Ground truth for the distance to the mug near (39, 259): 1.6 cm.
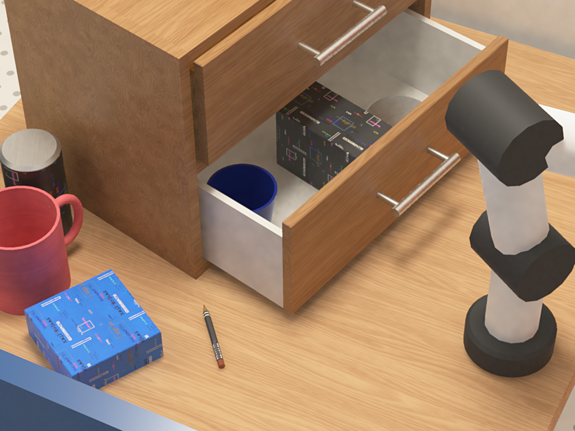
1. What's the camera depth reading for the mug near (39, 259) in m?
That 1.6 cm doesn't fit this picture. I'd estimate 1.56 meters.
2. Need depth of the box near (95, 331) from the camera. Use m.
1.54 meters
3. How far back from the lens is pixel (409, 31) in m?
1.78 meters
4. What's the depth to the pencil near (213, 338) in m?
1.58 meters
